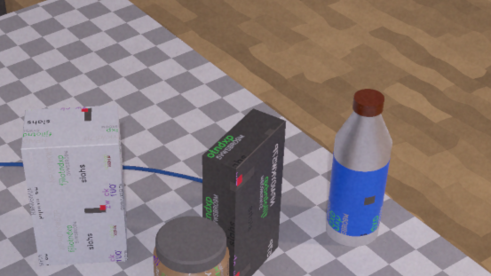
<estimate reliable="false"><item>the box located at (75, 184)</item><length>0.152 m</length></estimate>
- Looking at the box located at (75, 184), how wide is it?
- 0.095 m
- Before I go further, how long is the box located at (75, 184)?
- 0.171 m
